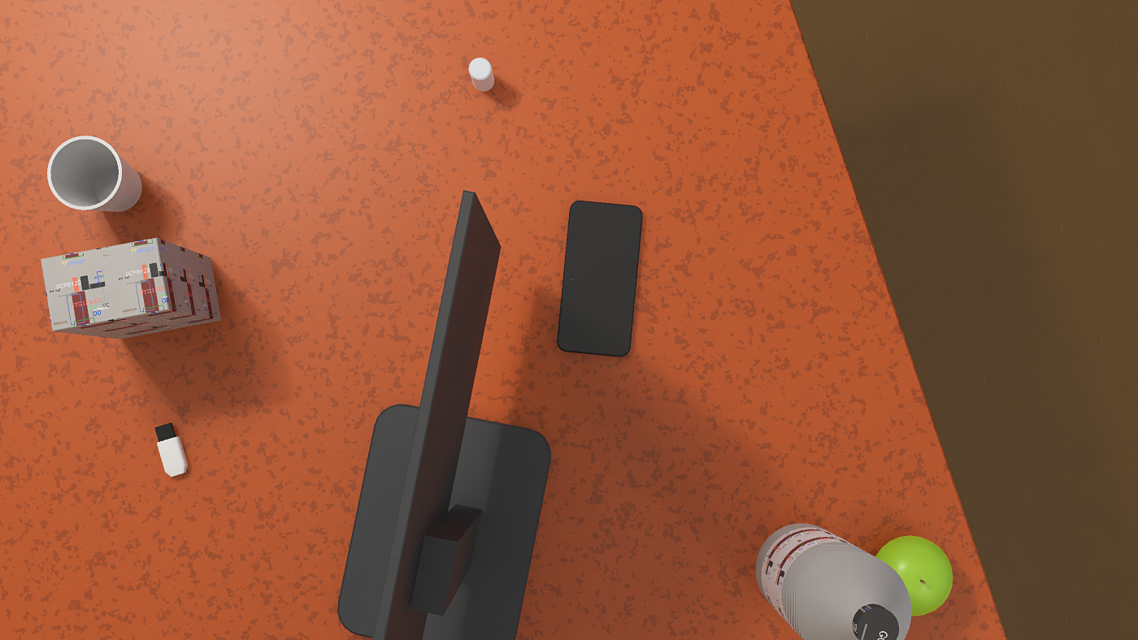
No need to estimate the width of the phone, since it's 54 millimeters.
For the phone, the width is 54 millimeters.
